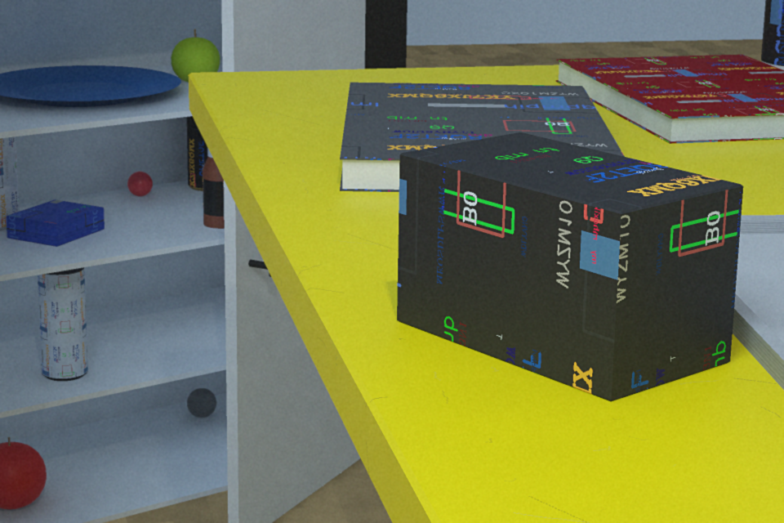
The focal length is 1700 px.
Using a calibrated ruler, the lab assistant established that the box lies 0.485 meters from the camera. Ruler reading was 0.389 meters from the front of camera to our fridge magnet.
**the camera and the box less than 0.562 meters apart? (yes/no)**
yes

